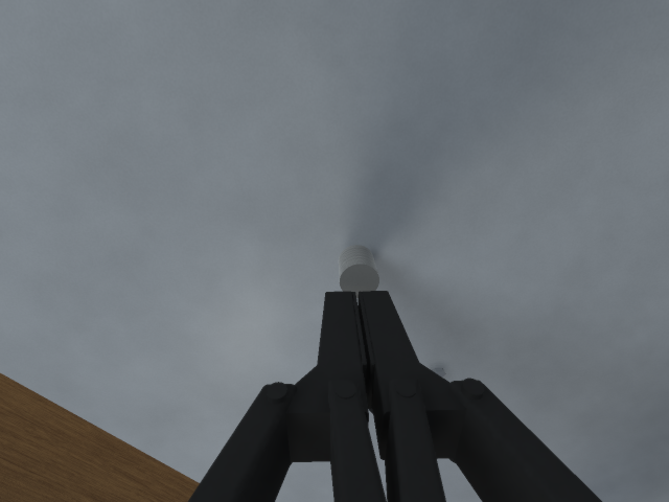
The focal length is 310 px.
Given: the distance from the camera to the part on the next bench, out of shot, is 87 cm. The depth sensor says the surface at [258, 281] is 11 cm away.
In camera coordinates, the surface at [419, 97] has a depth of 8 cm.
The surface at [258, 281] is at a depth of 11 cm.
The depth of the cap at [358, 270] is 9 cm.
